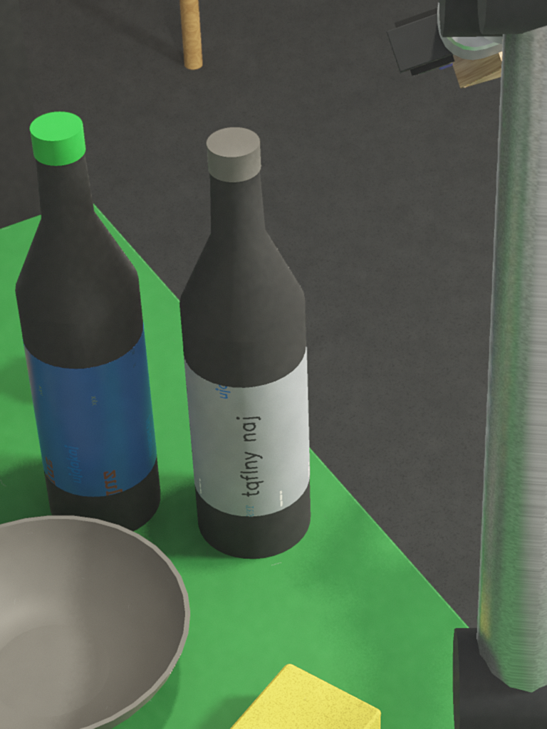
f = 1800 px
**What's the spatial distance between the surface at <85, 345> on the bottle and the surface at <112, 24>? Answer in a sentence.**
A string stretched from the surface at <85, 345> on the bottle to the surface at <112, 24> would measure 190.7 cm.

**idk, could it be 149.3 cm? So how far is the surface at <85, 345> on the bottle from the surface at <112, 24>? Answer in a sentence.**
Going straight from the surface at <85, 345> on the bottle to the surface at <112, 24> covers 190.7 cm.

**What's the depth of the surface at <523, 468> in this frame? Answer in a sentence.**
The z-distance from the camera to the surface at <523, 468> is 81.4 cm.

